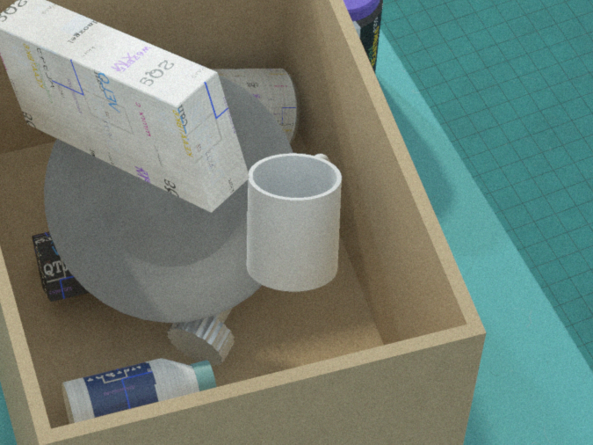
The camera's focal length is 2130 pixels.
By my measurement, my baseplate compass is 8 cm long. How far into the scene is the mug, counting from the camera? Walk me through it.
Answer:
Real size ≈ 10.0 cm
Edges: (292, 290), (295, 154)
Apparent size = sqrt((295 - 292)^2 + (290 - 154)^2) = 136 px
Distance = focal length * real size / apparent size = 2130 * 10.0 / 136 = 156.6 cm
